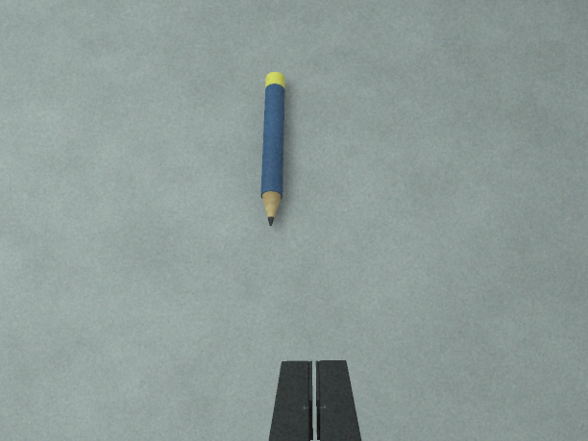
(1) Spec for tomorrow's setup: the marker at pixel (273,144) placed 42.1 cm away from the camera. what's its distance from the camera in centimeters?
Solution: 35.3 cm
